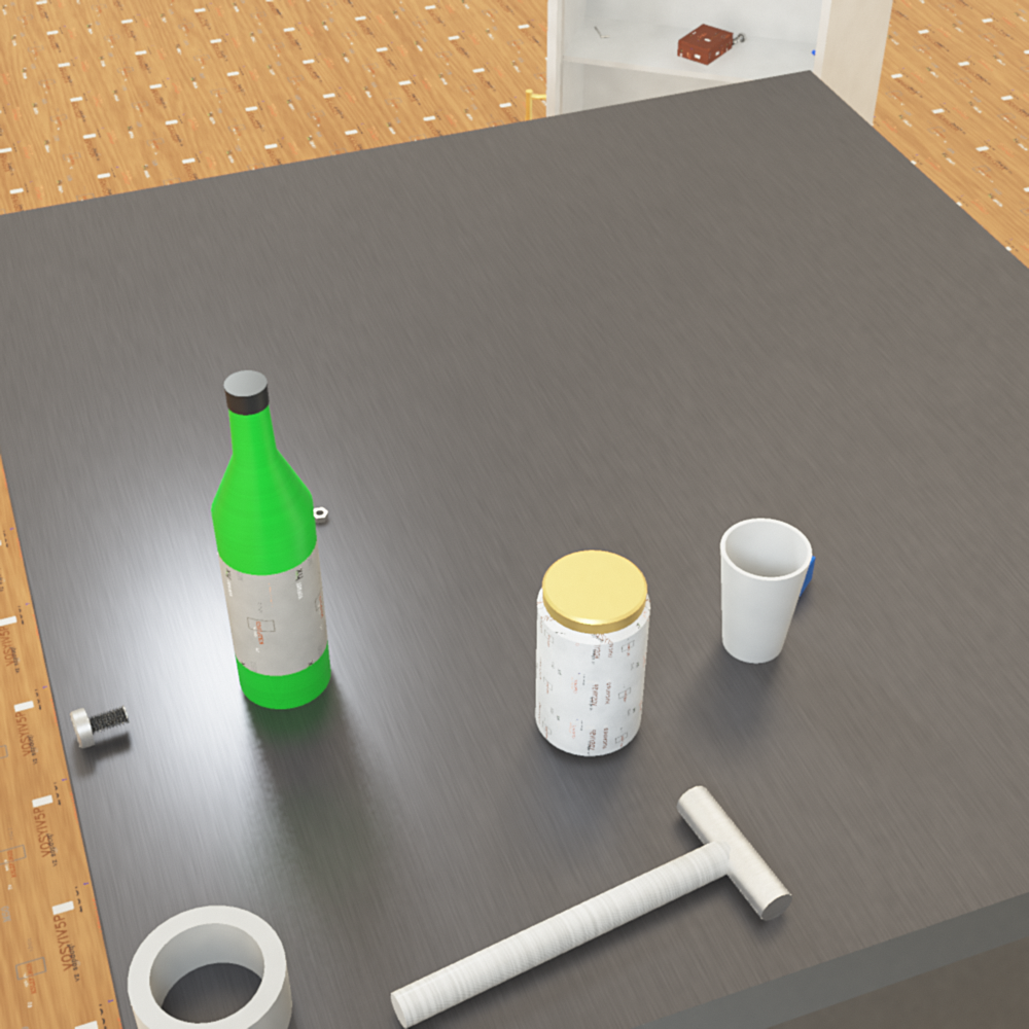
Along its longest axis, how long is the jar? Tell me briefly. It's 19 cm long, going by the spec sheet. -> I'll go with the given 19 cm.
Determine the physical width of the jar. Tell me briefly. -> 9.4 cm wide.
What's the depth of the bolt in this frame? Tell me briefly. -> The depth is 146.7 cm.
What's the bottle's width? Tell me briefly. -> 8.5 cm
